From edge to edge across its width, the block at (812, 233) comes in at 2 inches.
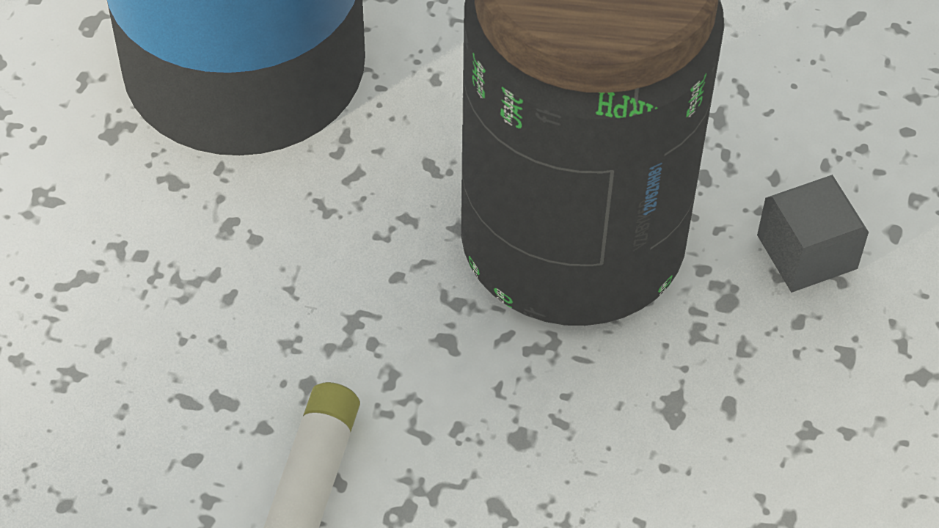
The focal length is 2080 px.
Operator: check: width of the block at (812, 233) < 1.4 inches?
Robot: no
